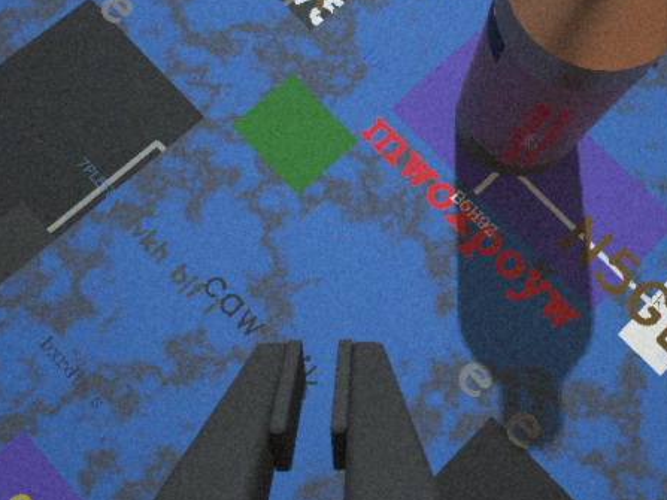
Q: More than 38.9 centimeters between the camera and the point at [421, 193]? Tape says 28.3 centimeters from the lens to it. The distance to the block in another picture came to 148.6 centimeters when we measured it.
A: no
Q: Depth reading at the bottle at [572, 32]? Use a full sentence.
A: The range from the camera to the bottle at [572, 32] is 17.2 centimeters.
